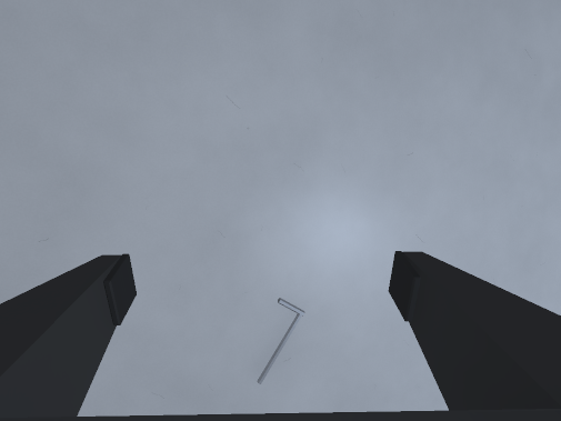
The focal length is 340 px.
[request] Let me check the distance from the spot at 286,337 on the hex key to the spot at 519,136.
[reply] 22.1 centimeters
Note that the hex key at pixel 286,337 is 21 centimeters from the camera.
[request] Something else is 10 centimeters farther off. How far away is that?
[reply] 31 centimeters
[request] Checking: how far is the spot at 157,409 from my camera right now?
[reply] 19.2 centimeters
